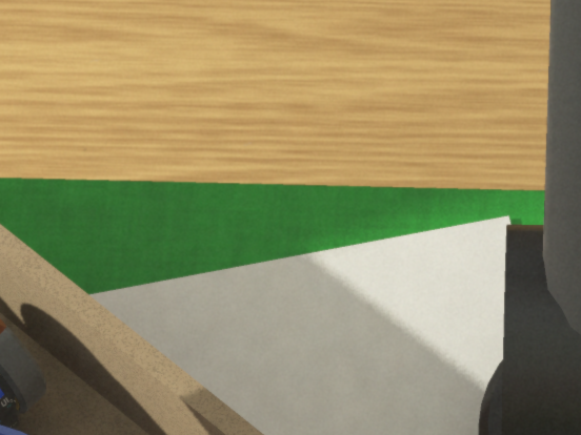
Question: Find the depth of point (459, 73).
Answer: ~1.821 meters

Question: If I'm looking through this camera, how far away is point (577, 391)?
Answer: ~0.832 meters

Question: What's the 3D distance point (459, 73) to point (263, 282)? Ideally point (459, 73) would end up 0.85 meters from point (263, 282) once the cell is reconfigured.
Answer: ~0.829 meters

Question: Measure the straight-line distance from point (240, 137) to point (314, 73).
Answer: ~0.083 meters

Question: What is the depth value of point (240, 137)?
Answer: ~1.804 meters

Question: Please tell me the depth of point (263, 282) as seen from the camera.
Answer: ~1.019 meters

